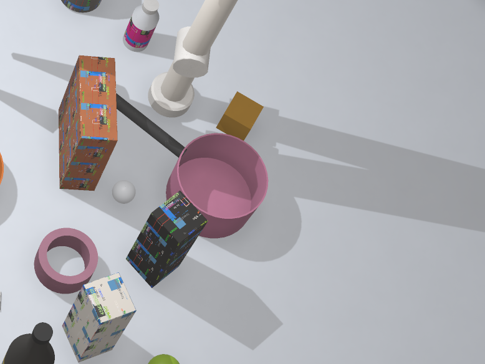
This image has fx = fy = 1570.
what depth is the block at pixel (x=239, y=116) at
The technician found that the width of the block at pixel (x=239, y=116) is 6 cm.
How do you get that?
Real size = 6.0 cm (given)
Edges: (226, 109), (253, 125)
Size in the image = √((253 - 226)² + (125 - 109)²) = 31 px
Depth = focal length · real size / size in the image = 1570 · 6.0 / 31 = 303.9 cm
